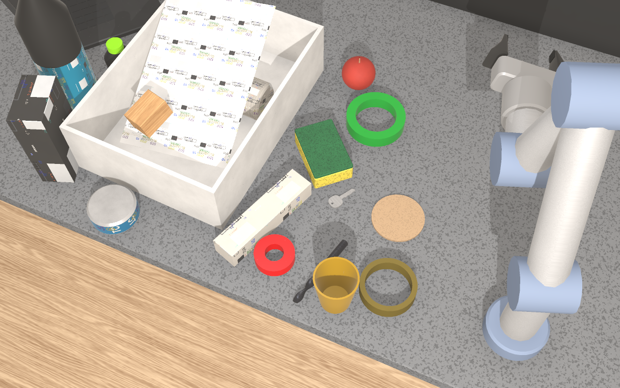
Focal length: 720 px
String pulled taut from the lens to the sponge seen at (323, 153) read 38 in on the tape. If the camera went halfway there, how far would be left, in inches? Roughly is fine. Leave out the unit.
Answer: 19
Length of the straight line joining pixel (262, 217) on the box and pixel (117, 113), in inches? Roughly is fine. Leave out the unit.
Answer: 11
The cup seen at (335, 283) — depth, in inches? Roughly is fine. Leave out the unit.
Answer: 35
